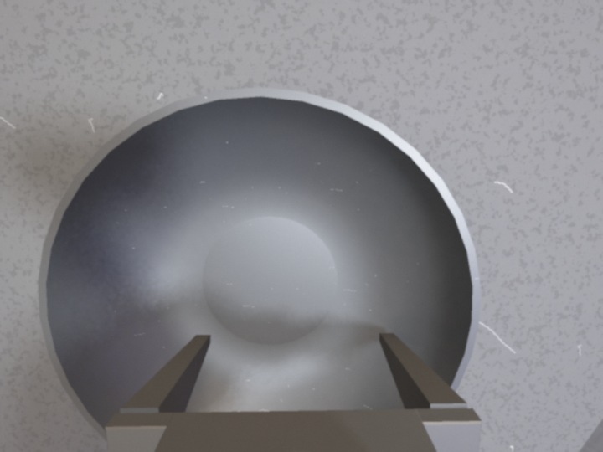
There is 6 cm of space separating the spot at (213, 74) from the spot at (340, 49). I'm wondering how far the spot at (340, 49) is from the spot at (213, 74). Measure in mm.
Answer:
60 mm
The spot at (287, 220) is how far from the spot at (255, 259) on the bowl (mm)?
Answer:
26 mm
